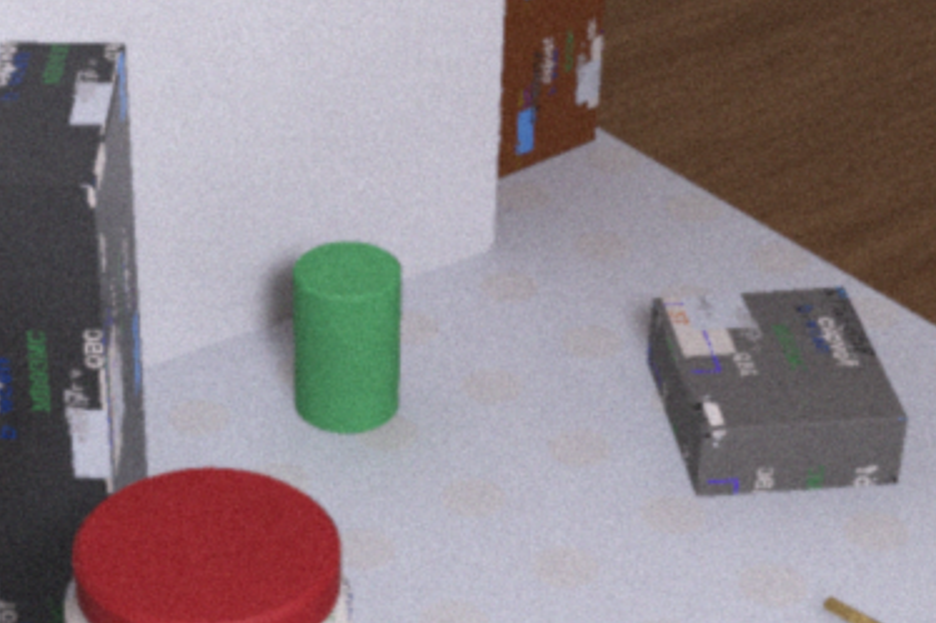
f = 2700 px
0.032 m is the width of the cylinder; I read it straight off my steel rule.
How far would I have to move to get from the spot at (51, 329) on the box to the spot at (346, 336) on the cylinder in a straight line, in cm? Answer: Approx. 17.1cm.
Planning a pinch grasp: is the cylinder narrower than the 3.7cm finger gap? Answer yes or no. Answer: Yes.
